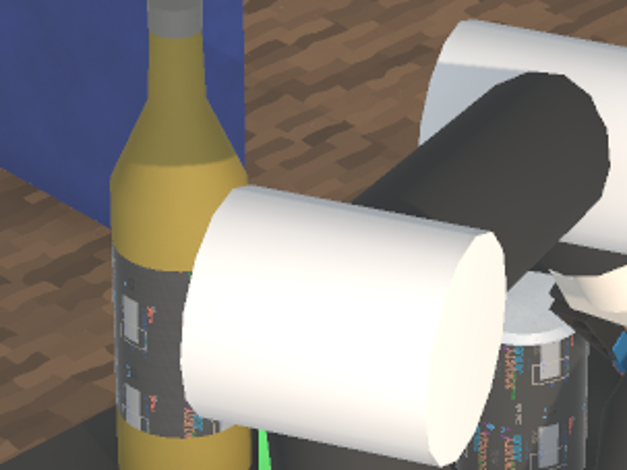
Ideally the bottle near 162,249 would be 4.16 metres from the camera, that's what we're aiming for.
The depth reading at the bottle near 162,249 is 3.07 metres.
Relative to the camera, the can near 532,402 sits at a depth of 3.12 metres.
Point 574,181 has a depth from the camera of 2.74 metres.
